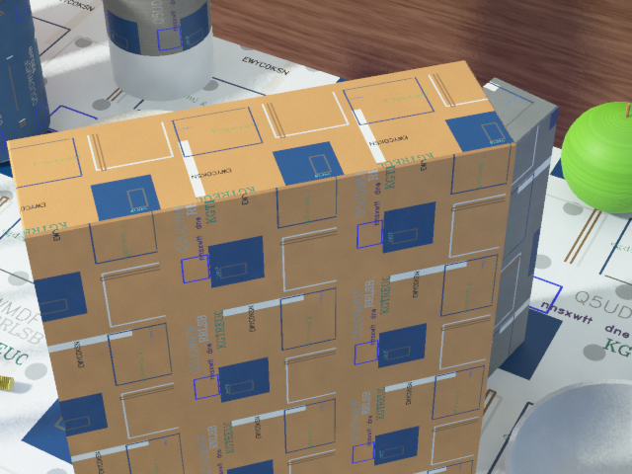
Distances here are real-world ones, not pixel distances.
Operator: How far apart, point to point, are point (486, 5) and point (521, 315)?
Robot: 456 millimeters
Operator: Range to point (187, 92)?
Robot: 982 millimeters
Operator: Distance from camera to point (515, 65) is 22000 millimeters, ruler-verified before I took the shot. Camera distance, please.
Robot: That 22000 millimeters doesn't fit this picture. I'd estimate 1194 millimeters.
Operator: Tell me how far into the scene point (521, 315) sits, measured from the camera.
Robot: 786 millimeters
